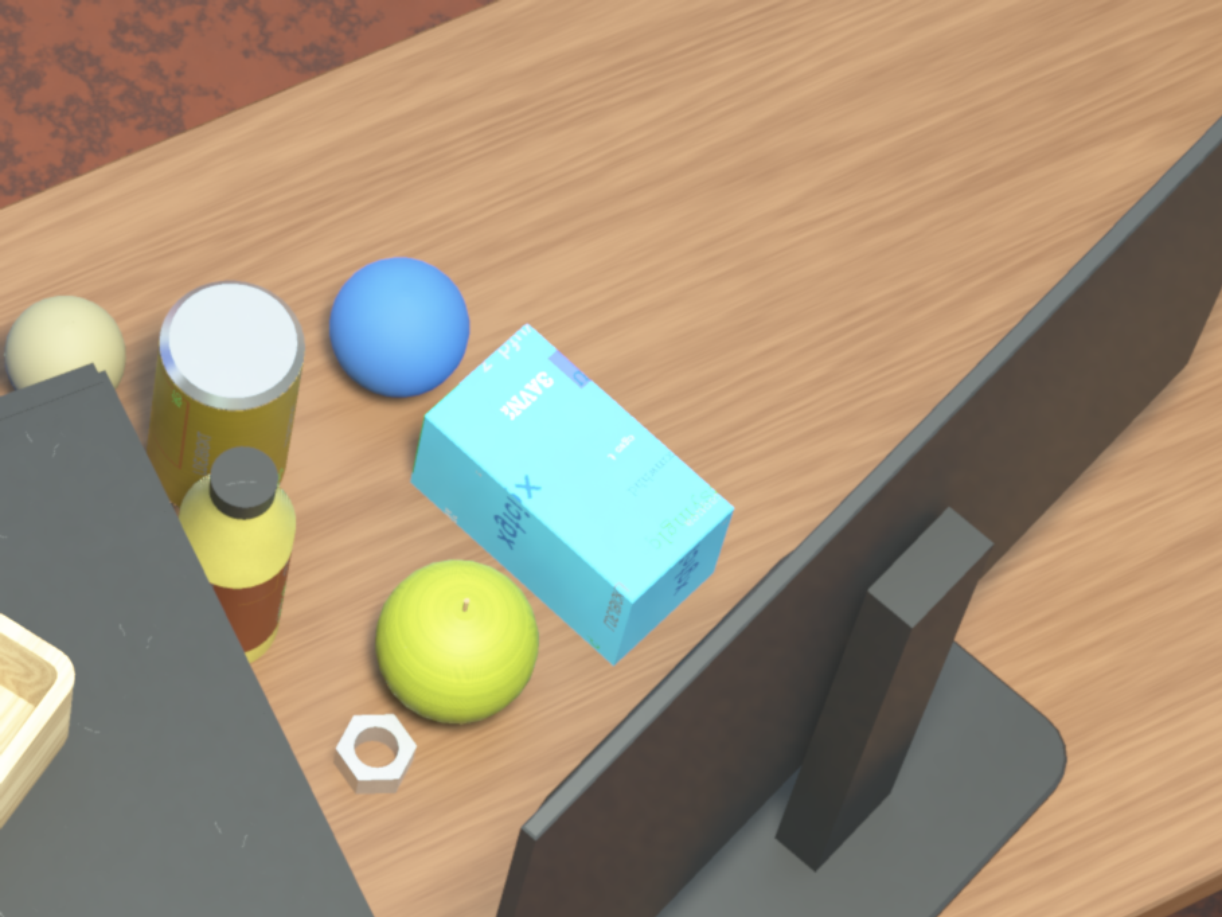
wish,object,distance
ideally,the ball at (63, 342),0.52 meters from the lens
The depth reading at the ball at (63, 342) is 2.81 meters.
